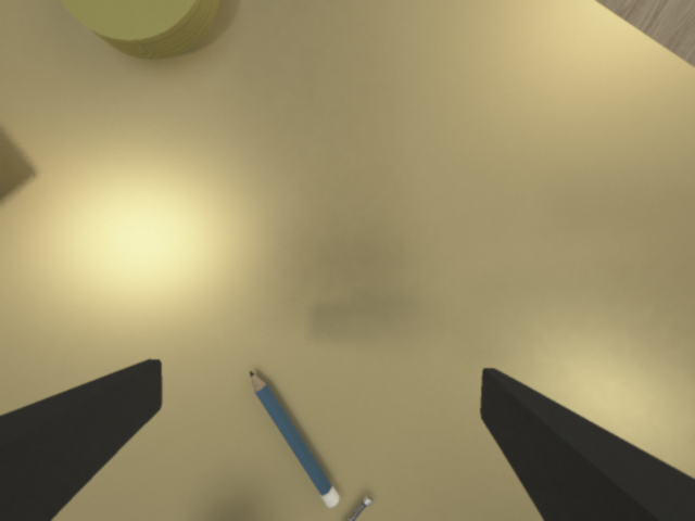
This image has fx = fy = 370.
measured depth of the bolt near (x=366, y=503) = 20 cm
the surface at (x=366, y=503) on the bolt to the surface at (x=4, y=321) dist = 21 cm
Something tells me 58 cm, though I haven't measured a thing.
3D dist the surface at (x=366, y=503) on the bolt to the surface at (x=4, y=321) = 21 cm
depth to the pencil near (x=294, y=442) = 19 cm
